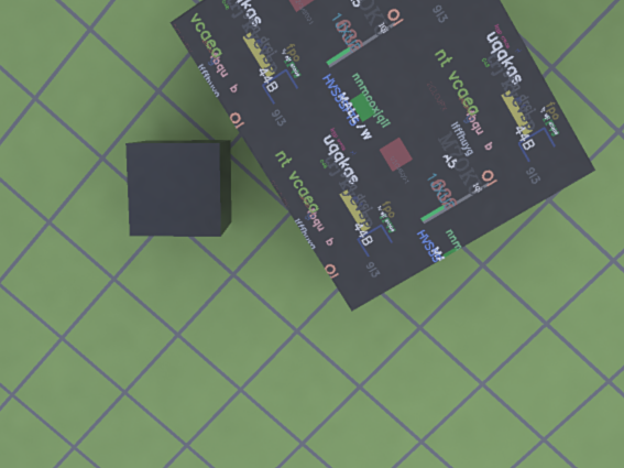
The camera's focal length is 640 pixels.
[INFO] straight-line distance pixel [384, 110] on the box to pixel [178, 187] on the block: 7.2 centimetres
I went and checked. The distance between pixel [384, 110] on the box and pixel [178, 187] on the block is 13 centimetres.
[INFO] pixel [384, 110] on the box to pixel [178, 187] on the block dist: 13 centimetres
